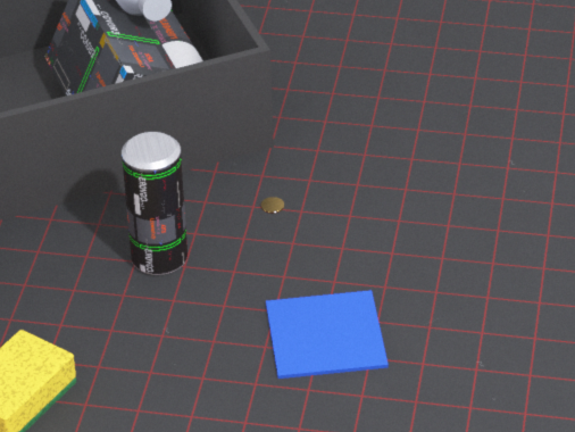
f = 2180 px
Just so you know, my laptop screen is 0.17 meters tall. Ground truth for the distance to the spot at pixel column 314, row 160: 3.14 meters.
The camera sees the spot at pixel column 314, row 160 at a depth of 3.14 meters.
